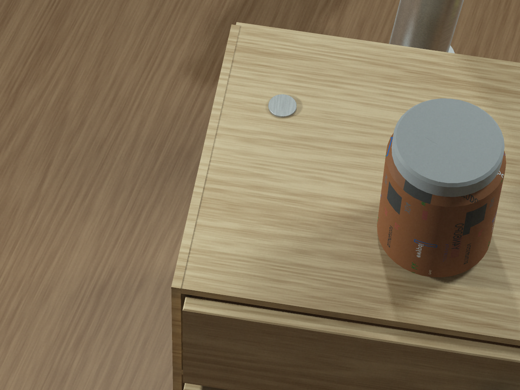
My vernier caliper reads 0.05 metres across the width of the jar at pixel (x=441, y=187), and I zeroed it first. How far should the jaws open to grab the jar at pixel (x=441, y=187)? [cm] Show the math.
Actual size = 5.0 cm (from the question)
So the width is 5.0 cm.
